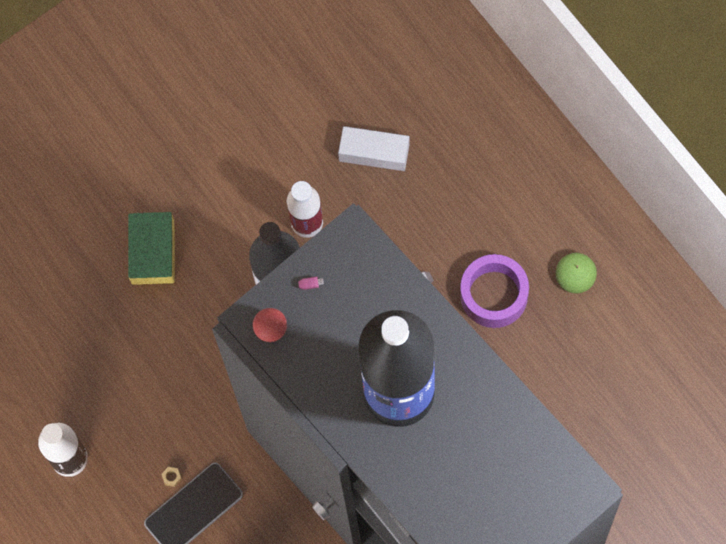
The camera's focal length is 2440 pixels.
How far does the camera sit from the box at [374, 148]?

~12.3 ft

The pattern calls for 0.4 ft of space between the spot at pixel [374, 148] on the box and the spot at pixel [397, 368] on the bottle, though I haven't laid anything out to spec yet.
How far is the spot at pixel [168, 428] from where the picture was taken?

~12.1 ft

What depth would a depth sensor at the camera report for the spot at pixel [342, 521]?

~11.3 ft

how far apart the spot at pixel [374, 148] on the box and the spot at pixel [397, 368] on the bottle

~3.2 ft

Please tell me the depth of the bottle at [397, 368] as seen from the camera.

~9.2 ft

